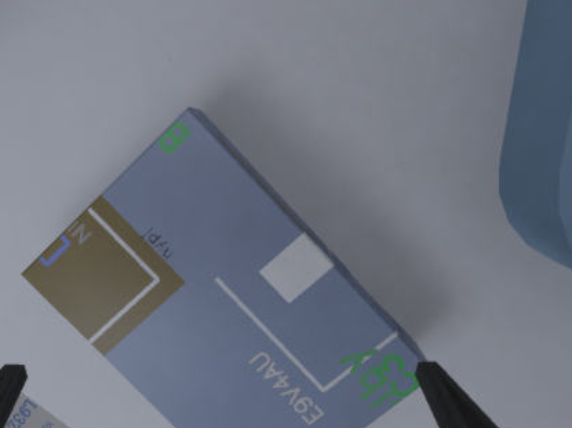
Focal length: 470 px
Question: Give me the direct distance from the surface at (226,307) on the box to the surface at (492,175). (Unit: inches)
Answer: 4.1 inches

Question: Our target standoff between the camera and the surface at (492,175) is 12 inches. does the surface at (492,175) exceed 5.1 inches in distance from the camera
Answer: Yes

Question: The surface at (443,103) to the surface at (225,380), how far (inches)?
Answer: 4.7 inches

